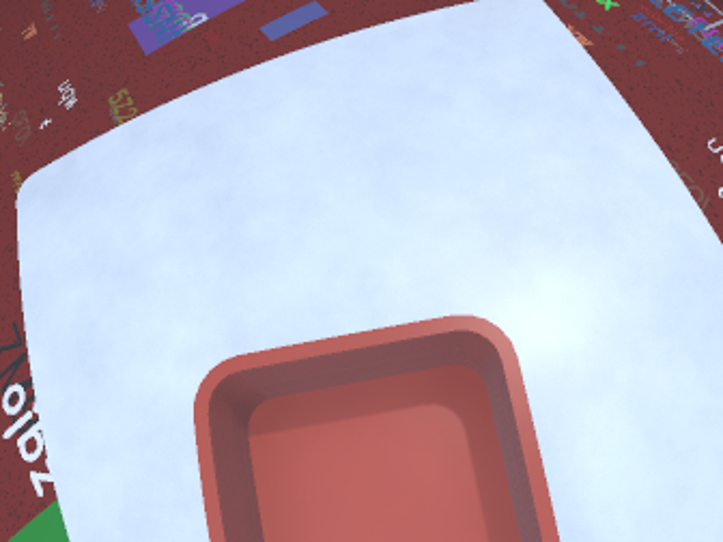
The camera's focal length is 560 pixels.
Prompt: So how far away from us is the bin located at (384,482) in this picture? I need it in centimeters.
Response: The depth of the bin located at (384,482) is 25.7 cm.

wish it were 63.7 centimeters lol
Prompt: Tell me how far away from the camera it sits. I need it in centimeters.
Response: The distance between the lens and the bin located at (384,482) is 25.7 cm.

